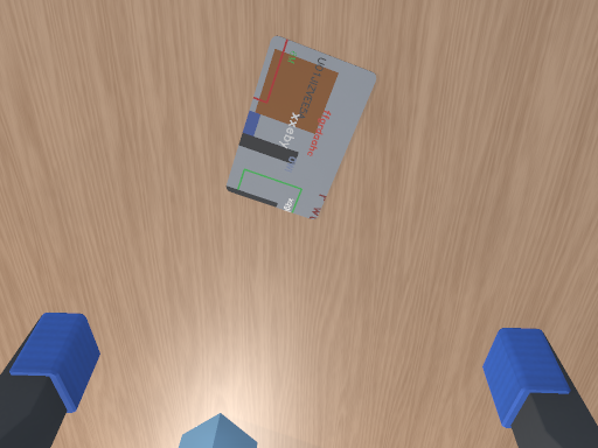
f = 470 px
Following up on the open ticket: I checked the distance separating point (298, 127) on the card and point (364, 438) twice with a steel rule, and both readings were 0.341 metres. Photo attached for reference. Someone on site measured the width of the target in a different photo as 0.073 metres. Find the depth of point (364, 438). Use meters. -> In camera coordinates, point (364, 438) has a depth of 0.492 metres.
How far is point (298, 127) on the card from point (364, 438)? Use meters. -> Measured in 3D, the distance from point (298, 127) on the card to point (364, 438) is 0.341 metres.
